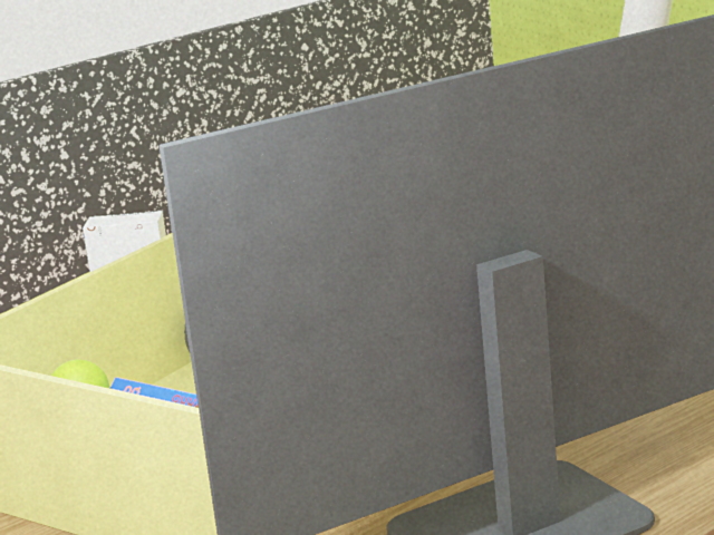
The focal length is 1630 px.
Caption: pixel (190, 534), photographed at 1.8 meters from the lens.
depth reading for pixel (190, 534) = 1.8 meters
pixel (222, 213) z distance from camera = 1.54 meters
